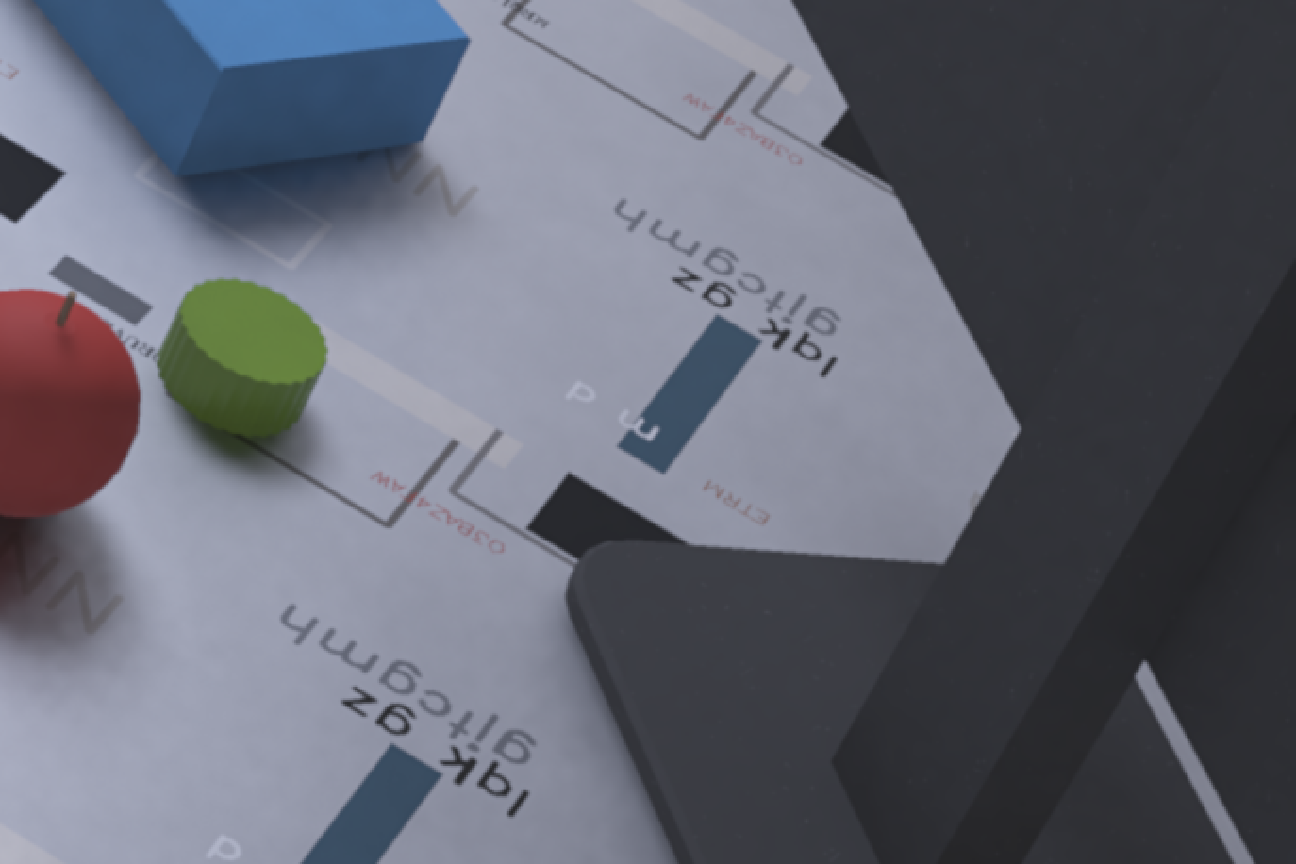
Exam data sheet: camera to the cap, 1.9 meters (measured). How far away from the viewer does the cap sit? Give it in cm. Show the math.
Depth ≈ 190.0 cm (your figure)
No estimate is needed, so the answer is 190.0 cm.
